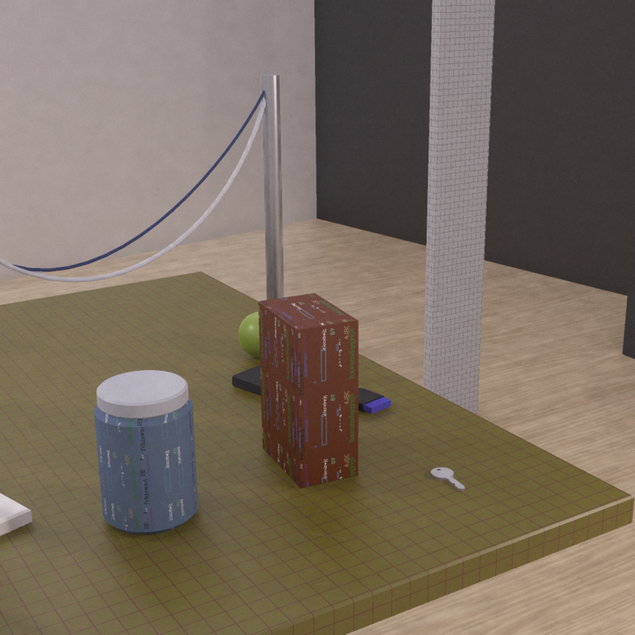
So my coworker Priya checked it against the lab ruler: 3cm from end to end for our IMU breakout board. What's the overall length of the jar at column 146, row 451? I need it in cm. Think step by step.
Depth ≈ 89.4 cm
Opposite edges: (141, 371), (150, 534)
Apparent size = √((150 − 141)² + (534 − 371)²) = 163 px
Focal length ≈ 1020 px
Real size = depth × apparent size / focal length = 89.4 × 163 / 1020 = 14.3 cm
